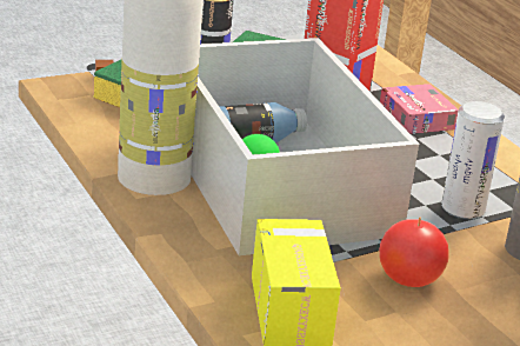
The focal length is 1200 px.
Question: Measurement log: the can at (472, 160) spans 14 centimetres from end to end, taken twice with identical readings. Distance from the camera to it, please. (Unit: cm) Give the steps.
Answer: Real span ~ 14.0 cm (your figure)
Opposite edges: (460, 218), (483, 103)
Span in pixels = sqrt((483 - 460)**2 + (218 - 103)**2) = 117 px
Distance = focal length * real span / span in pixels = 1200 * 14.0 / 117 = 143.6 cm
